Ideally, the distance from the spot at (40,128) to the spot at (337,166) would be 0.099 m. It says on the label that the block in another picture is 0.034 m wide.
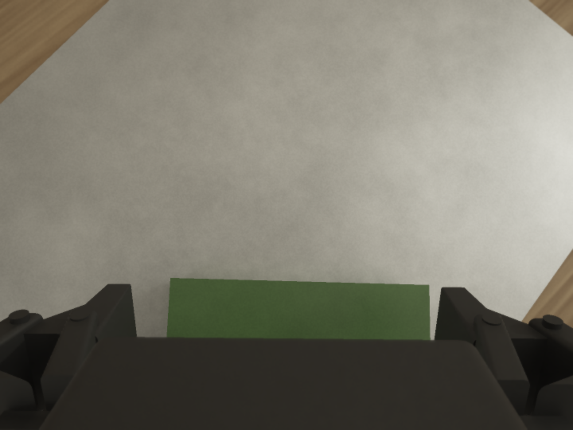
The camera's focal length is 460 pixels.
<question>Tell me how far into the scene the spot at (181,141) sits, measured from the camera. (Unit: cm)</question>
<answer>21 centimetres</answer>
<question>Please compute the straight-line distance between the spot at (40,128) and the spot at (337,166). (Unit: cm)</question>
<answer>13.4 centimetres</answer>
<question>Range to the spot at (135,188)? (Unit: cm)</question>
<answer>20.5 centimetres</answer>
